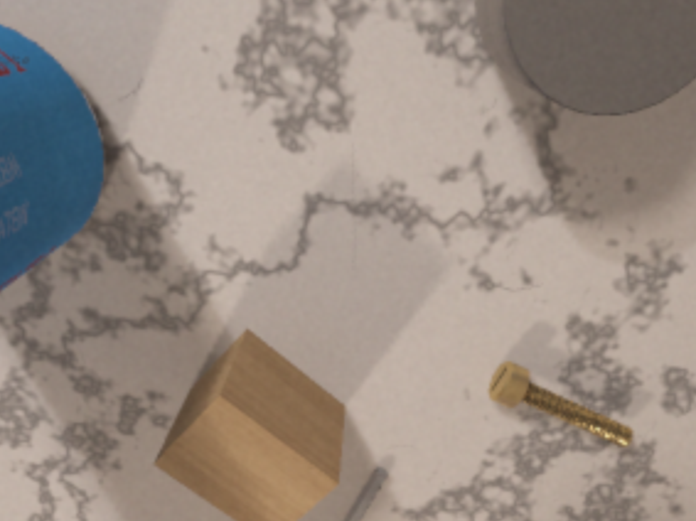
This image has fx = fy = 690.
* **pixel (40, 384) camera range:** 7.5 inches
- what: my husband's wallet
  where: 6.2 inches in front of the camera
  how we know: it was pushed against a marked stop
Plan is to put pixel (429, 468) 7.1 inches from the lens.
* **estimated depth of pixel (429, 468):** 7.7 inches
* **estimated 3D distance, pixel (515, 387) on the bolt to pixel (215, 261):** 3.2 inches
